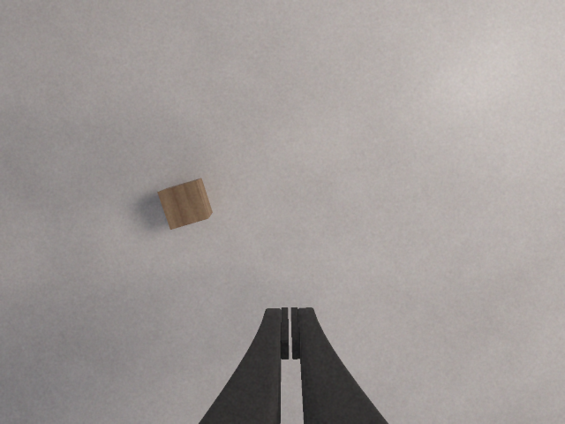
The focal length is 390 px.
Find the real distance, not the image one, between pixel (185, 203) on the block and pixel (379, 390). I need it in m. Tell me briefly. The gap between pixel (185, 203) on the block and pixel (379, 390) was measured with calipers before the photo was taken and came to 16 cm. Straight-line distance, pixel (185, 203) on the block to pixel (379, 390): 0.16 metres.
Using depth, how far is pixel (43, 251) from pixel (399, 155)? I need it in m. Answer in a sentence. From pixel (43, 251) to pixel (399, 155) it is 0.199 metres.
